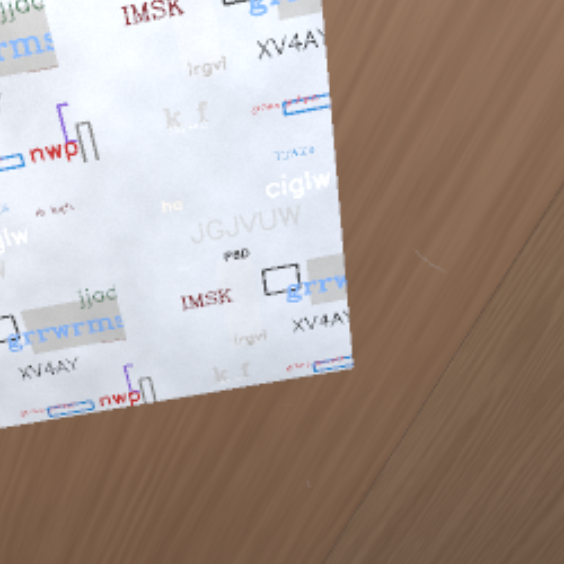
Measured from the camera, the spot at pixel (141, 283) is 363 millimeters away.
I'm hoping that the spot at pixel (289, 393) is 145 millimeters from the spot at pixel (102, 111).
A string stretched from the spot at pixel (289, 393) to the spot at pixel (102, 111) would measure 156 millimeters.
